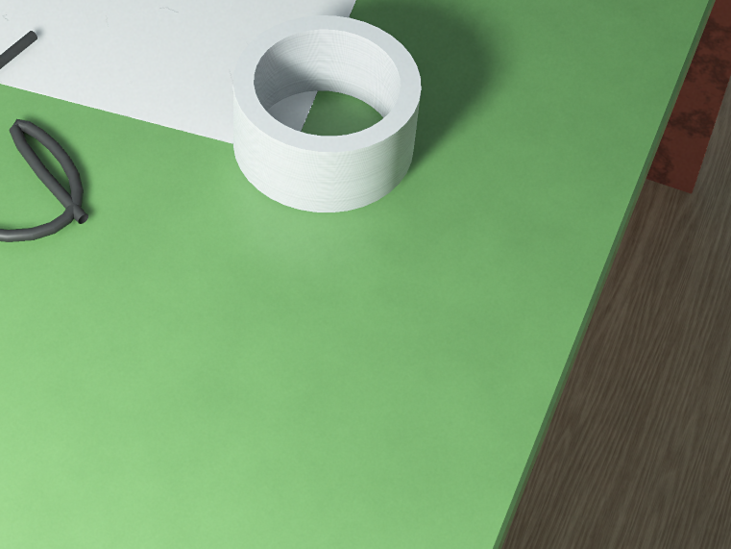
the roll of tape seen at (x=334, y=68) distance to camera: 89.2 cm
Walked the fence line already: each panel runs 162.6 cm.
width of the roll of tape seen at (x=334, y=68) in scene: 9.3 cm
